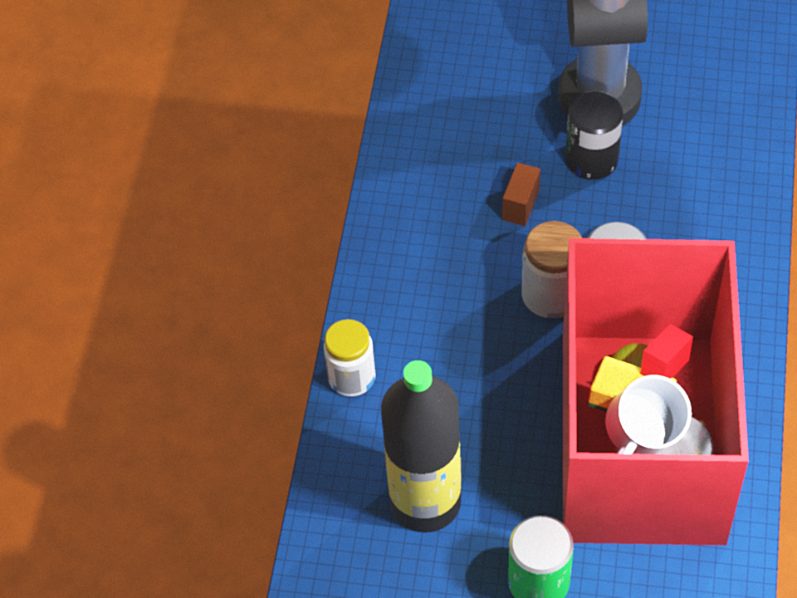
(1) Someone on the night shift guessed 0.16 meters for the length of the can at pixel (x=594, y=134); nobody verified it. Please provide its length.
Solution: 0.12 meters
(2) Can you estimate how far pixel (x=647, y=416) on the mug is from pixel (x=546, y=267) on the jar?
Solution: 0.26 meters
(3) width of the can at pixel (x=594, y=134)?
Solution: 0.07 meters
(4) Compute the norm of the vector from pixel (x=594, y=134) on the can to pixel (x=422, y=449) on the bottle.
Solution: 0.59 meters
